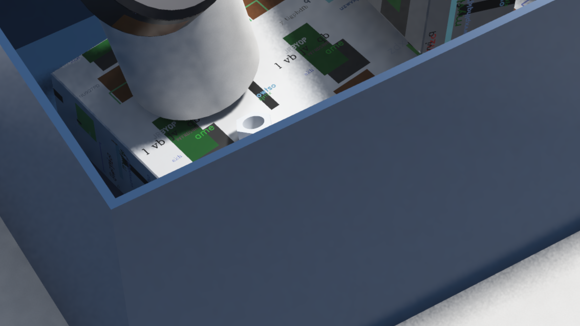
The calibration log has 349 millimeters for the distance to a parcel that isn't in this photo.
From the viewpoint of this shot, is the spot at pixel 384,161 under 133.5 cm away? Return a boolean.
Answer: true
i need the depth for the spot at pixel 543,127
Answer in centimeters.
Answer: roughly 110.2 cm
